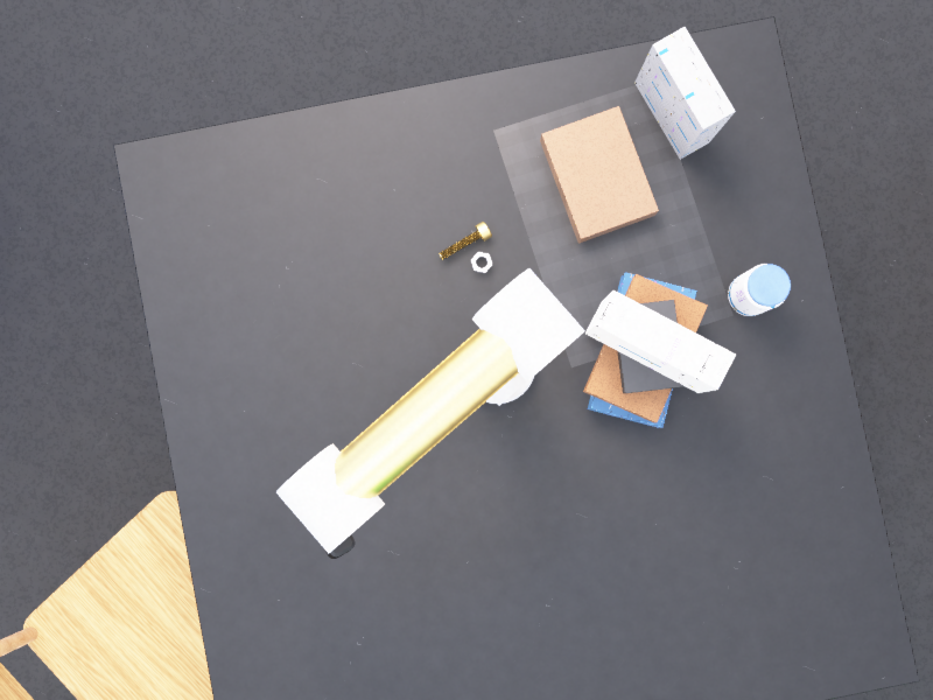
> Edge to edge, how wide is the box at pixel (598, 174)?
around 14 centimeters
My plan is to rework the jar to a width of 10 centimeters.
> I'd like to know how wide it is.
around 7 centimeters
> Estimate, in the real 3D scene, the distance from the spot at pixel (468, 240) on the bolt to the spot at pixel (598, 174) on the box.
around 25 centimeters
